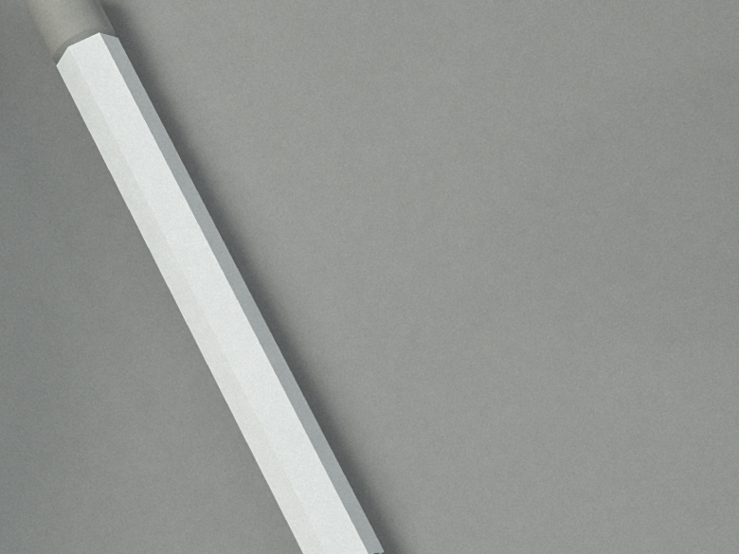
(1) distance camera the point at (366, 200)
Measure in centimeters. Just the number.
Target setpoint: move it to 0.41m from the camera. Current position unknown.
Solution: 30.7
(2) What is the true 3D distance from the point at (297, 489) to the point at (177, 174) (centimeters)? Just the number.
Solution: 5
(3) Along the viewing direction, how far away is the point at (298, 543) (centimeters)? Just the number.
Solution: 28.6
